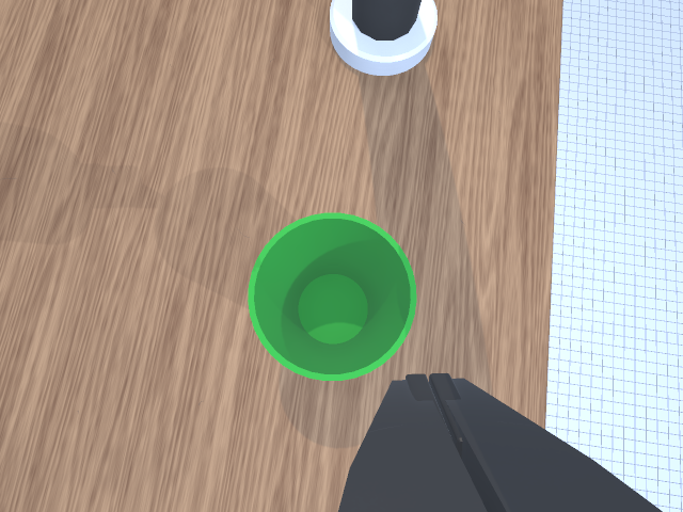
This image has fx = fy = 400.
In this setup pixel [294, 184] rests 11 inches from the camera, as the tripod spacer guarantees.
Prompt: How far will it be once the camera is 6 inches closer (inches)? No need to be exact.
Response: 5 inches

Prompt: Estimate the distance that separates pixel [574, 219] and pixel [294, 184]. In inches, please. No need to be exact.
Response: 41 inches

